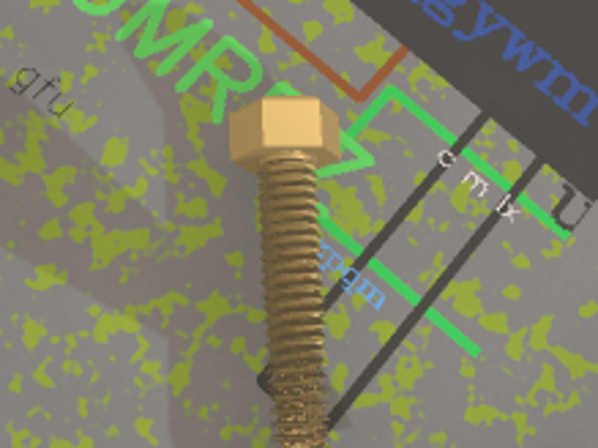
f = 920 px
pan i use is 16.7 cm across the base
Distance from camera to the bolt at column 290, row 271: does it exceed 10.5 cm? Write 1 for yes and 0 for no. 1
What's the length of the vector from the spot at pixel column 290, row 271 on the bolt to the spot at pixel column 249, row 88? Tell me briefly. That's roughly 3.6 cm.
